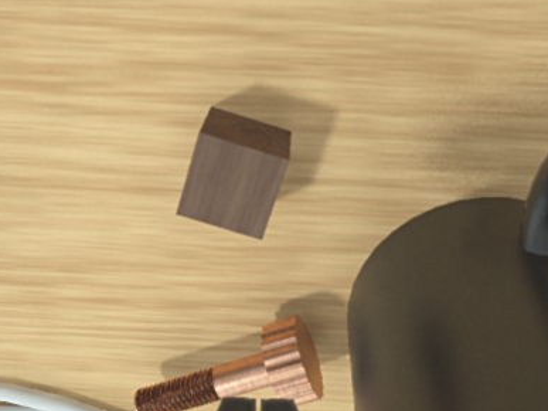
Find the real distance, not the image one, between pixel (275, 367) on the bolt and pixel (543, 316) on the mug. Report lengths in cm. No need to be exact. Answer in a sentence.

That's roughly 8 cm.

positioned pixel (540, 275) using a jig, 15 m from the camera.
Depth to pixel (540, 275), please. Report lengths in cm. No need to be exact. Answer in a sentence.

Roughly 15 cm. The 15 m figure must have the wrong number or unit.

